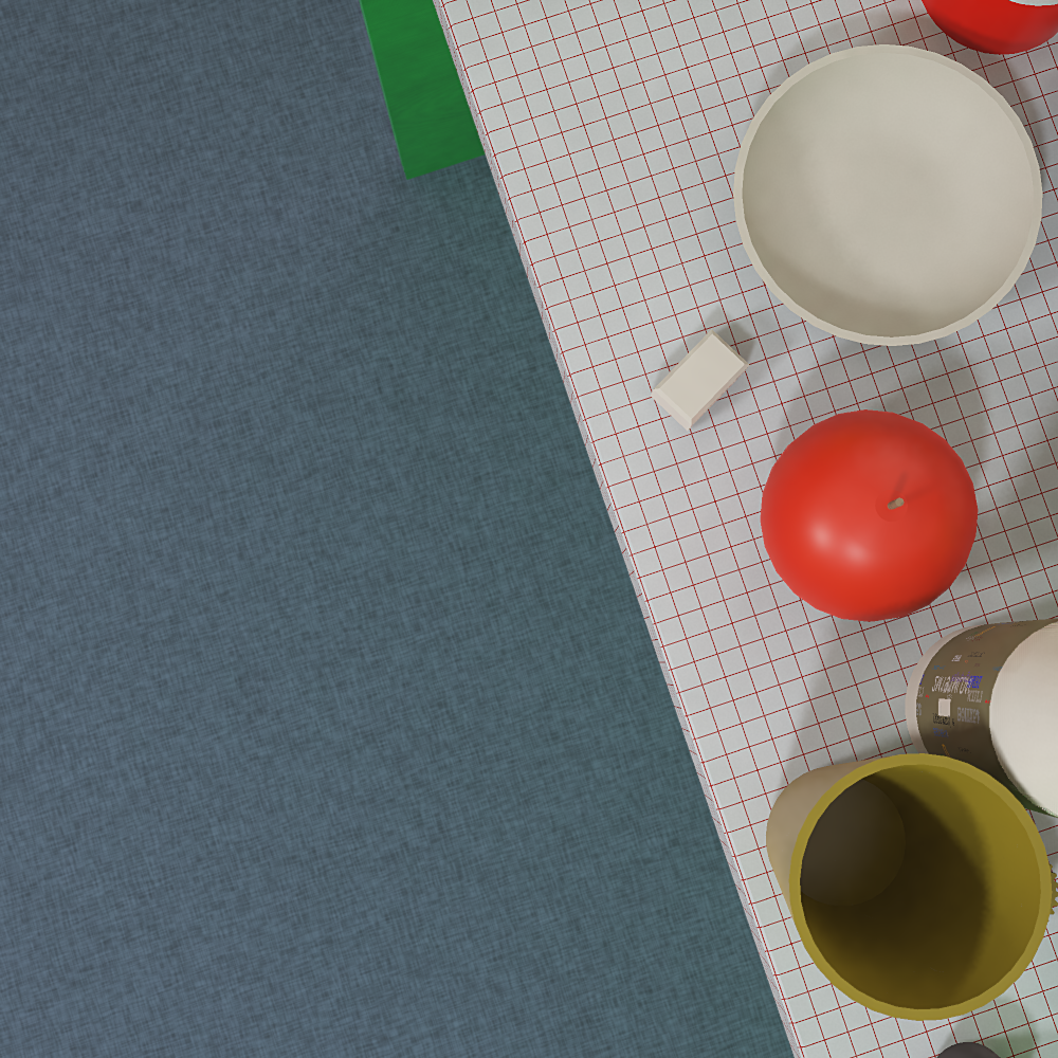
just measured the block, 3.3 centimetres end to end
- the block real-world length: 3.3 centimetres.
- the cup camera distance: 52.1 centimetres.
